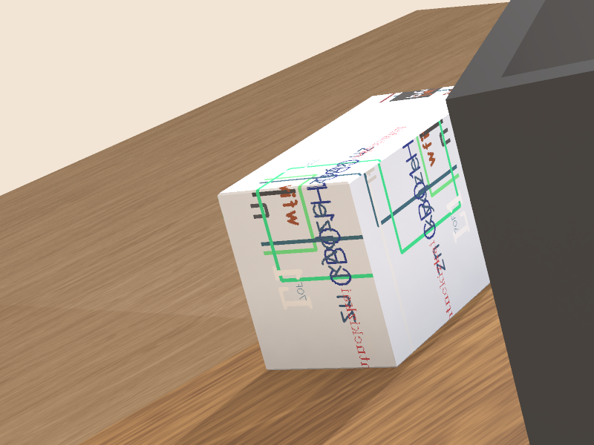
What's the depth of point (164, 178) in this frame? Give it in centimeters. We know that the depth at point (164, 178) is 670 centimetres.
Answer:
Point (164, 178) is at a depth of 670 centimetres.
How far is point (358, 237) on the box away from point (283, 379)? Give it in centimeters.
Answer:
A straight line from point (358, 237) on the box to point (283, 379) would be 9 centimetres long.
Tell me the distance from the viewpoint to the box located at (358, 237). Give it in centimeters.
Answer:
The distance between the lens and the box located at (358, 237) is 84.9 centimetres.
